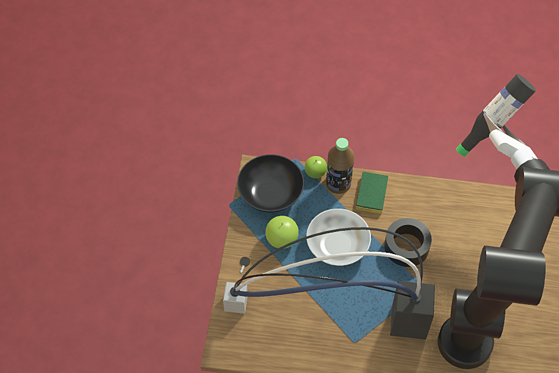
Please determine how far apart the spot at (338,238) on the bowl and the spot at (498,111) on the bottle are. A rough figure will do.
0.5 m or so.
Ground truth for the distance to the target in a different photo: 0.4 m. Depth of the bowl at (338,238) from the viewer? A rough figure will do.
Around 2.5 m.
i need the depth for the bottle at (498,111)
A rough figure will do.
About 2.3 m from the camera.
